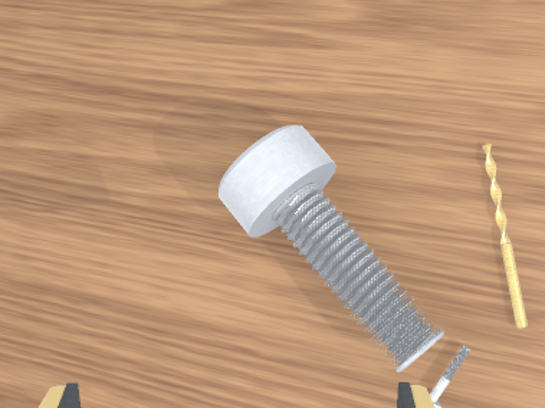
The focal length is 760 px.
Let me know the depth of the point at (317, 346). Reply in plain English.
Estimated at 10.7 in.

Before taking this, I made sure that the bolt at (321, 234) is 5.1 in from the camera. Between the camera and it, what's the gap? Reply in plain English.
5.1 in, as you mentioned.

